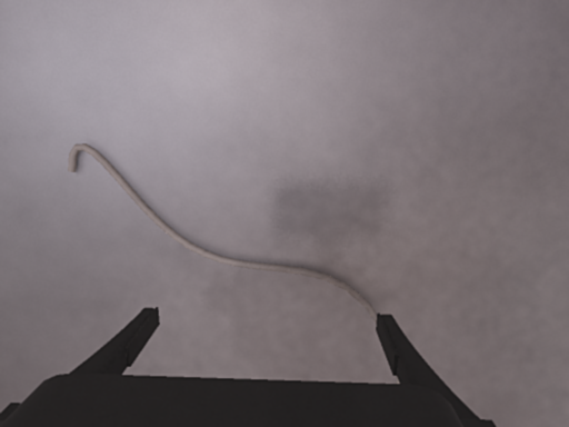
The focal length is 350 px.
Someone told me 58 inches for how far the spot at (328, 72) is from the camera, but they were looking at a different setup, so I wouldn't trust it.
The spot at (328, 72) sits 7.7 inches from the camera.
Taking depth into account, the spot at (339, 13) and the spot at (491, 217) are 5.9 inches apart.
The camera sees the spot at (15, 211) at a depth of 8.7 inches.
